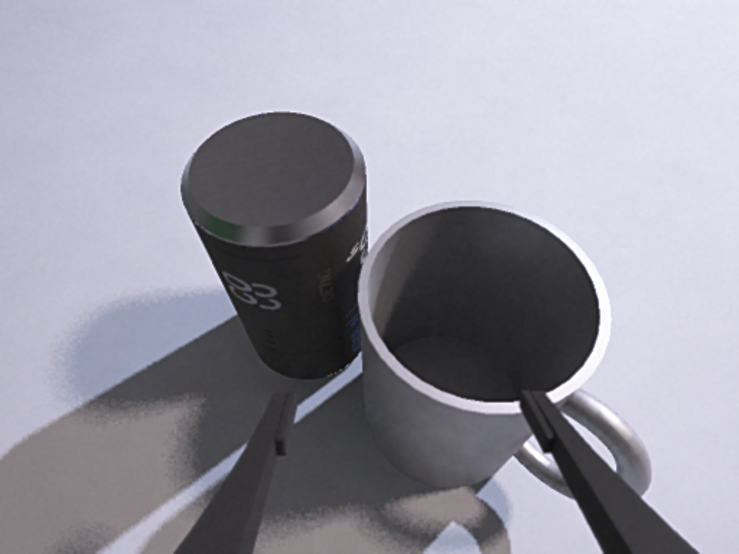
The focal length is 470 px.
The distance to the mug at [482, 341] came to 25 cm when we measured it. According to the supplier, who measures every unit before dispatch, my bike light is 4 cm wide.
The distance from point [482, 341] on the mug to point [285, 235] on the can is 13.9 cm.
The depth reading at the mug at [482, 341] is 25 cm.
